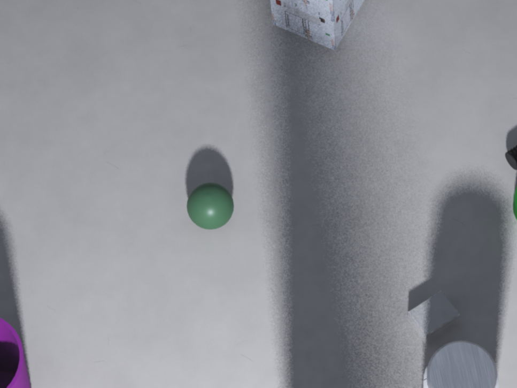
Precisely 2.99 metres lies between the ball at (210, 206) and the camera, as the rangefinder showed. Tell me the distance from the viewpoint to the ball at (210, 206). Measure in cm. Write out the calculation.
Distance = 299.0 cm, as given
There's nothing to calculate: the depth is 299.0 cm.
